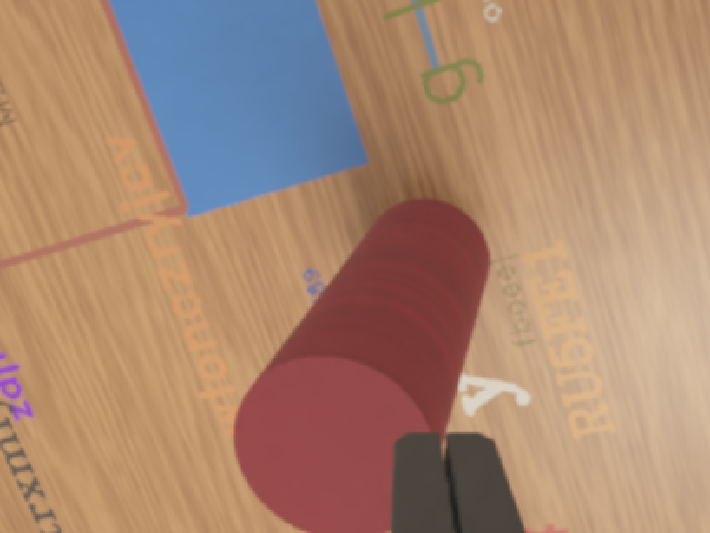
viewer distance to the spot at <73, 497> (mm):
249
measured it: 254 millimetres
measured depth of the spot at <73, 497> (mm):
254
